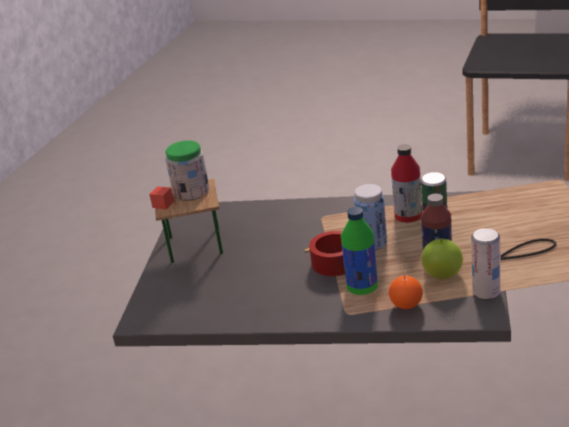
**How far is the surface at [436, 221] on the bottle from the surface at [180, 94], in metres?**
About 3.2m.

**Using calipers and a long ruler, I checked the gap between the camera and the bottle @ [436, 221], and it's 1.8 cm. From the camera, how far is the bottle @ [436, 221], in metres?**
1.8 cm can't be right. It looks like about 1.8m.

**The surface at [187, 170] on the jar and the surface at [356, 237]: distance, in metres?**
Approximately 0.4m.

